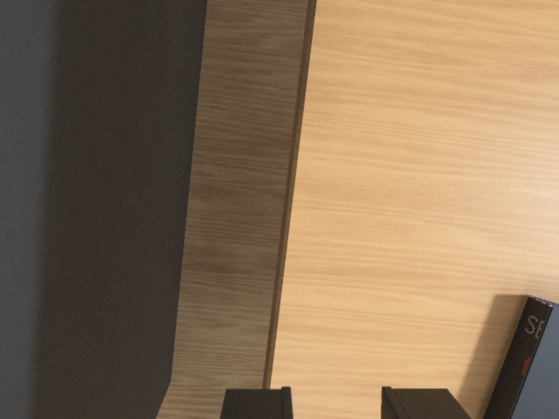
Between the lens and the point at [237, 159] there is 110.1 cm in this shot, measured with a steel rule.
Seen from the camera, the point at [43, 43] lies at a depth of 31.3 cm.
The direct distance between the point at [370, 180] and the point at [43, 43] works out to 28.1 cm.
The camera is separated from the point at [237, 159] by 110.1 cm.
